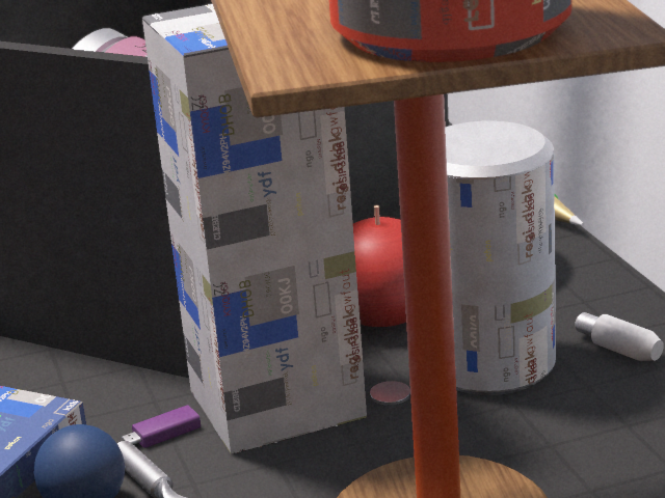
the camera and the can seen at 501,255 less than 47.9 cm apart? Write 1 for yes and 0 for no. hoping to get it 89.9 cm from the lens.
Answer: 0
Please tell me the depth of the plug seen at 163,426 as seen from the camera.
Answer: 71.5 cm
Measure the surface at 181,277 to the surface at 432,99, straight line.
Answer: 21.5 cm
